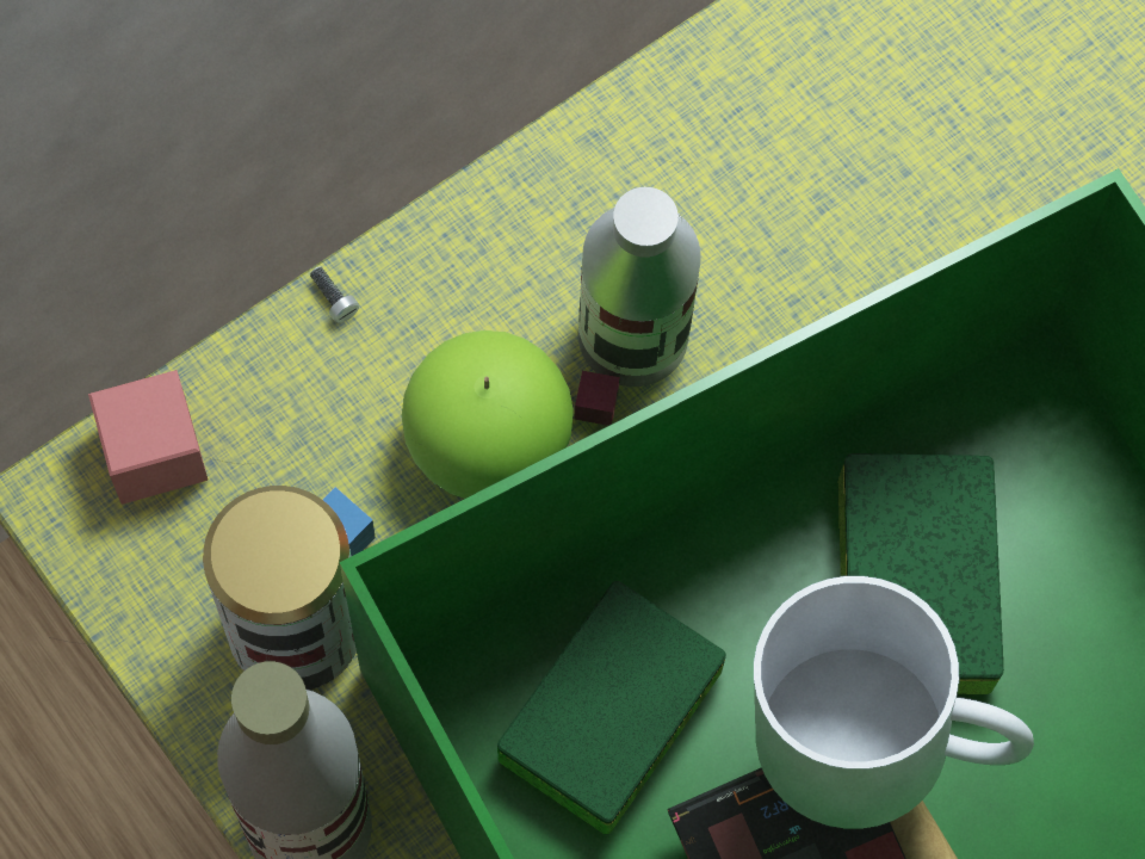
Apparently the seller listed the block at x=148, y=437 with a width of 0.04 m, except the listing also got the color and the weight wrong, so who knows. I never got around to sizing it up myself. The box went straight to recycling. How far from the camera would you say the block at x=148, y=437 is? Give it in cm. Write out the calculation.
True span ≈ 4.5 cm
Endpoints: (102, 449), (192, 425)
Span in the image = sqrt((192 - 102)^2 + (449 - 425)^2) = 93 px
Focal length ≈ 2730 px
Depth = focal length * true span / span in the image = 2730 * 4.5 / 93 = 132.1 cm
